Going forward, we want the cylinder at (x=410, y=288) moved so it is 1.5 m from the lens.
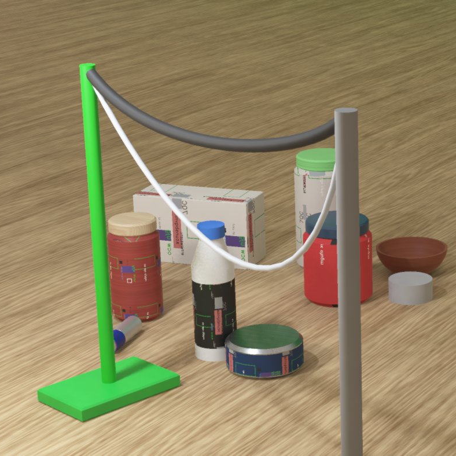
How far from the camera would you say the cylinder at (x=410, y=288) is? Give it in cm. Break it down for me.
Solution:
Real span ≈ 5.3 cm
Edges: (388, 288), (431, 288)
Apparent span = 431 − 388 = 43 px
Focal length ≈ 1480 px
Depth = focal length × real span ÷ apparent span = 1480 × 5.3 ÷ 43 = 182.4 cm
